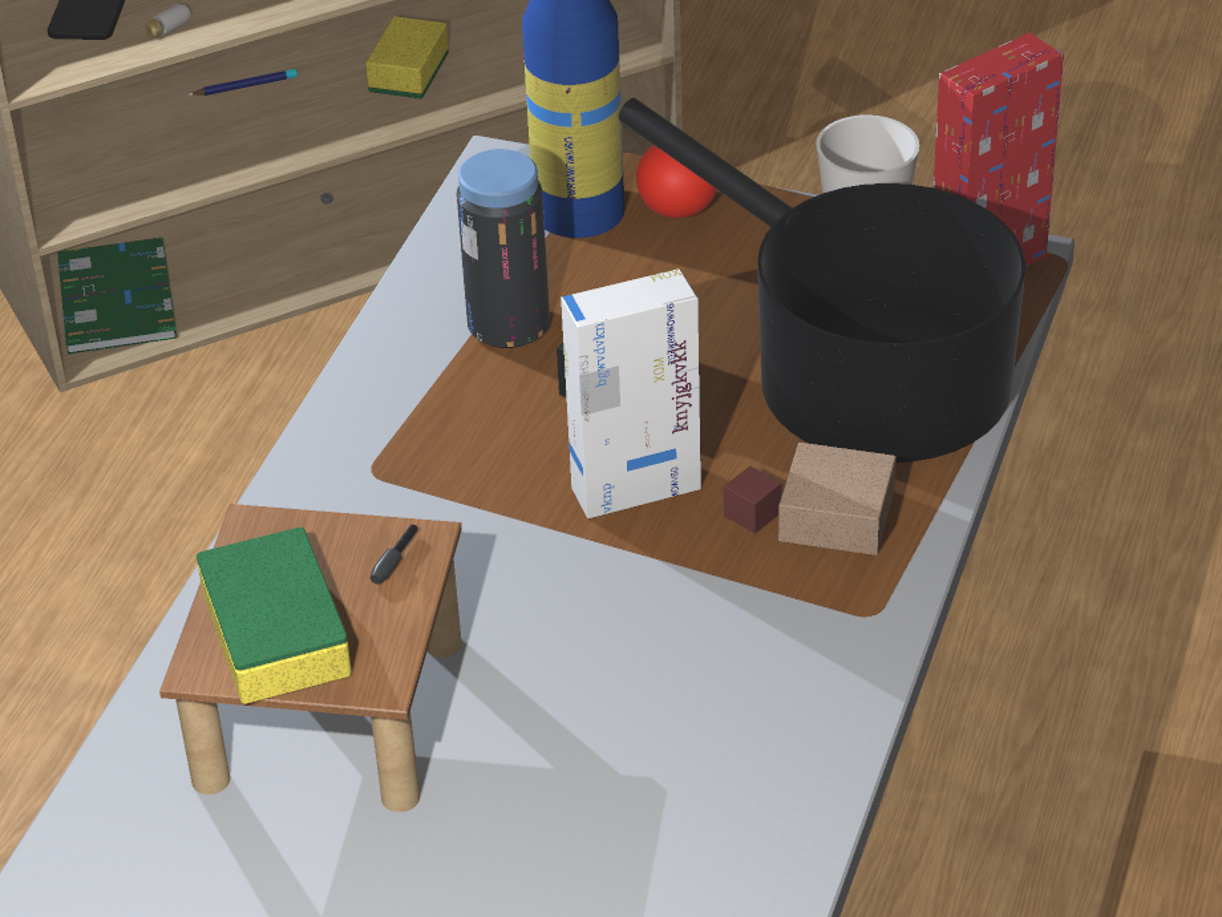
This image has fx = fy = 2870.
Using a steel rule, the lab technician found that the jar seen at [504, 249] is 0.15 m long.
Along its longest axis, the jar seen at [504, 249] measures 0.15 m.
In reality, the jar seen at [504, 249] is 0.06 m wide.
